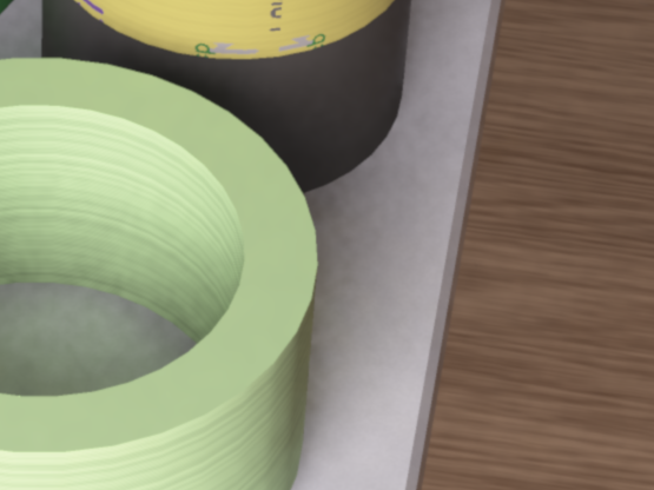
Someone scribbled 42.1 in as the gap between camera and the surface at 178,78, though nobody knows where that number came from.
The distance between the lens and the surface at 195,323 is 31.4 in.
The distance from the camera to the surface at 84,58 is 32.2 in.
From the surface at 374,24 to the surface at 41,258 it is 3.2 in.
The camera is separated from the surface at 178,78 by 31.8 in.
